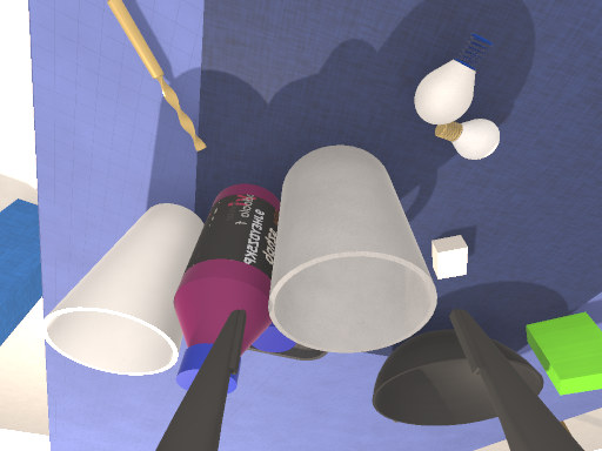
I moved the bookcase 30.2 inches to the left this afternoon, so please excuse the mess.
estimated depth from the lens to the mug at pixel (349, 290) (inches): 8.7
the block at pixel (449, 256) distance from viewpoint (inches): 10.4
